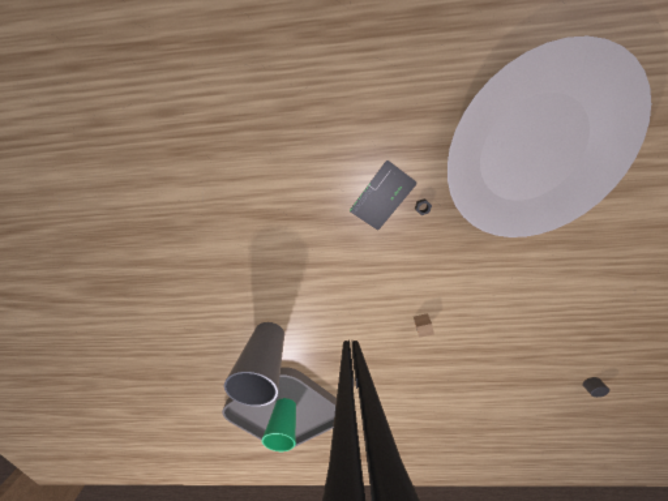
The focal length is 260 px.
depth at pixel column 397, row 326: 477 millimeters.
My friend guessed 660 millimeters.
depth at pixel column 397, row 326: 477 millimeters.
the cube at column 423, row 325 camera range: 440 millimeters.
